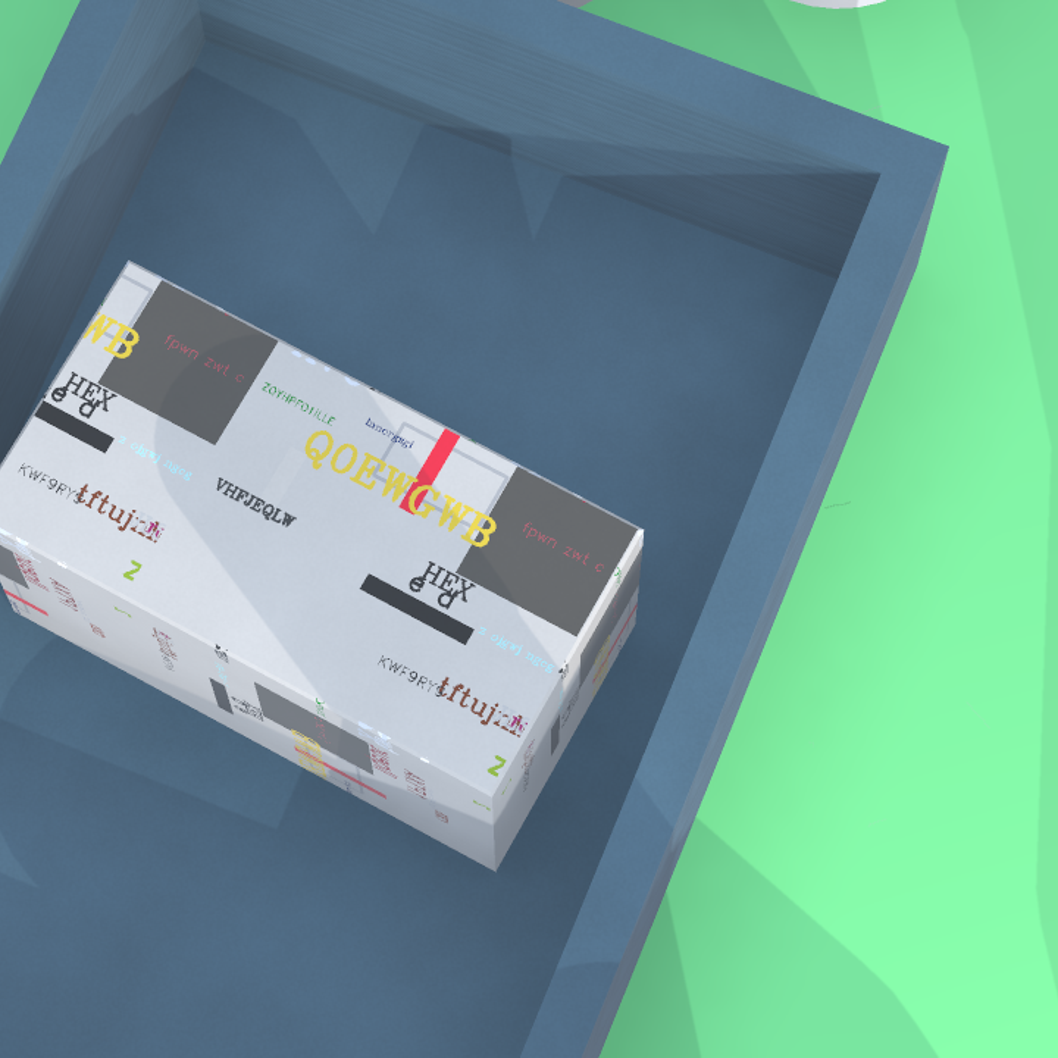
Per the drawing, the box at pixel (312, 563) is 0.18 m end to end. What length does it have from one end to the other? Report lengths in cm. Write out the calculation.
Actual size: about 18.0 cm (as stated)
No estimate is needed, so the answer is 18.0 cm.
